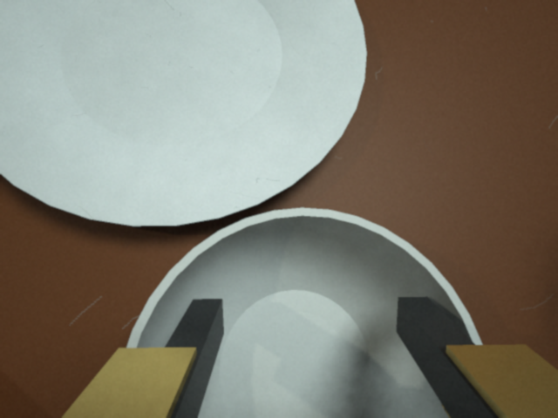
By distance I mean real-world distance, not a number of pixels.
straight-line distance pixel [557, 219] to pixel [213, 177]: 0.183 m
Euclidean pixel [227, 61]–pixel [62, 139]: 0.093 m
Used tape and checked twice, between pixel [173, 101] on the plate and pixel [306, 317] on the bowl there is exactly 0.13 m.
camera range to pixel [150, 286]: 0.149 m
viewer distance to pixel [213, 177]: 0.154 m
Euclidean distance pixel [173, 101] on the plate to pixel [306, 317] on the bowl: 0.13 m
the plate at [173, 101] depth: 0.173 m
